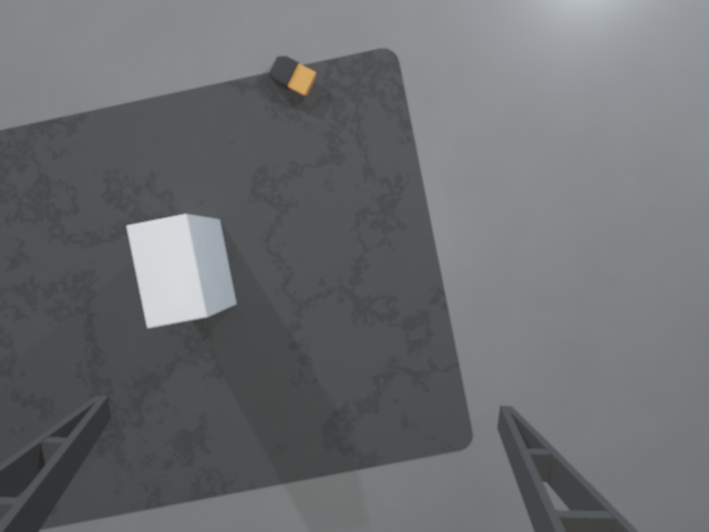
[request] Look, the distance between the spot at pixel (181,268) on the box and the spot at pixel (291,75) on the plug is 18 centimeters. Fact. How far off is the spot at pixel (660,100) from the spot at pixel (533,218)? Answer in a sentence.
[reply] It comes to 13.8 centimeters.
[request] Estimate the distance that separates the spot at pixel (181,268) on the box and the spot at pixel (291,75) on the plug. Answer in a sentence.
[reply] It comes to 18 centimeters.
